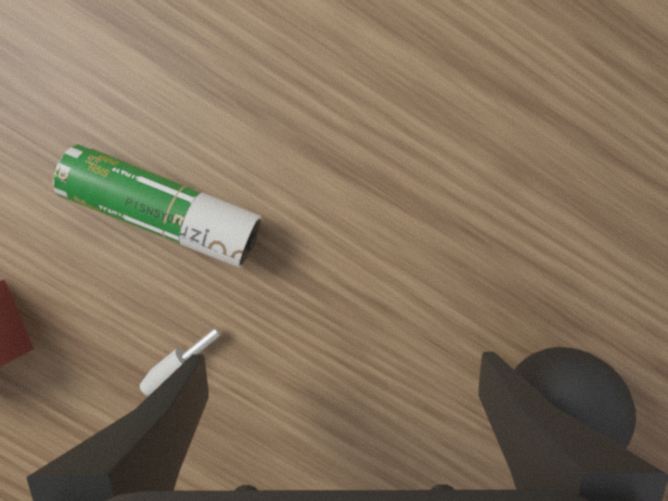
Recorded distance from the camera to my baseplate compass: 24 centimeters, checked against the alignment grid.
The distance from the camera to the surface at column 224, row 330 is 18 centimeters.
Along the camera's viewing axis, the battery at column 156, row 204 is 16 centimeters out.
